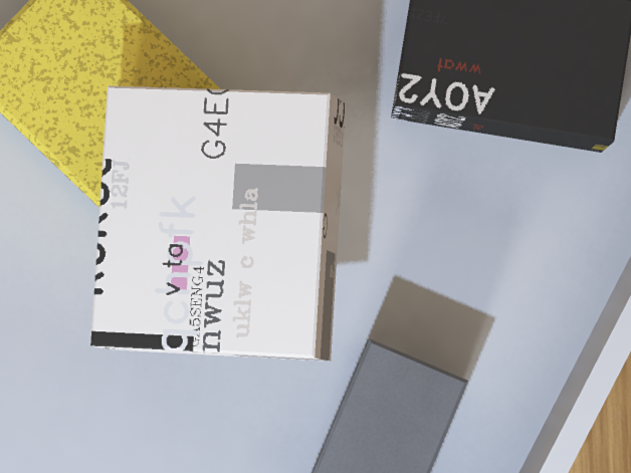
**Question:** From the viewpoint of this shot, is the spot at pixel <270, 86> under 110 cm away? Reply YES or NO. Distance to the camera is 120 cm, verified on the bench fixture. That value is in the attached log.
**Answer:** NO

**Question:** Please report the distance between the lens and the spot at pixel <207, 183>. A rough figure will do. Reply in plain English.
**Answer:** The depth of the spot at pixel <207, 183> is 111 cm.

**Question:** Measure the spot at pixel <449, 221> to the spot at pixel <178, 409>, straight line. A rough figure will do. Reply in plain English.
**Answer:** From the spot at pixel <449, 221> to the spot at pixel <178, 409> it is 14 cm.

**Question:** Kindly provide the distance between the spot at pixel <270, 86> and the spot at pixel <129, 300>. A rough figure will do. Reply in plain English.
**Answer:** Taking depth into account, the spot at pixel <270, 86> and the spot at pixel <129, 300> are 13 cm apart.

